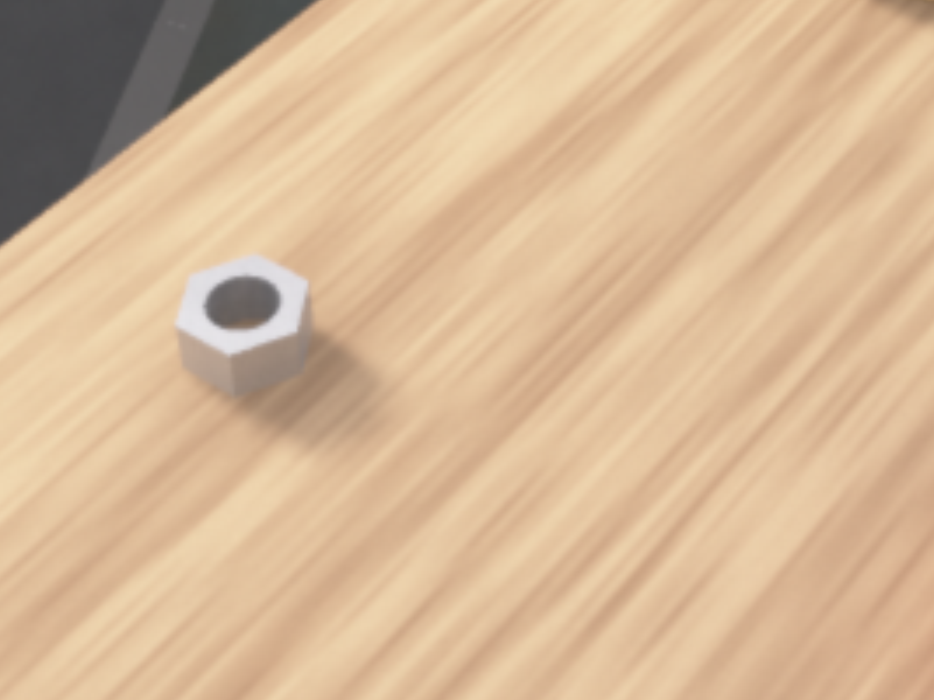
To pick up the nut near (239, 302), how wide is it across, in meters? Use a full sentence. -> The nut near (239, 302) has a width of 0.018 meters.
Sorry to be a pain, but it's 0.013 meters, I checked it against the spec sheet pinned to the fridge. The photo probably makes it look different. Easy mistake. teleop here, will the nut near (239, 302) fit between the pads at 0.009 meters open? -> No.
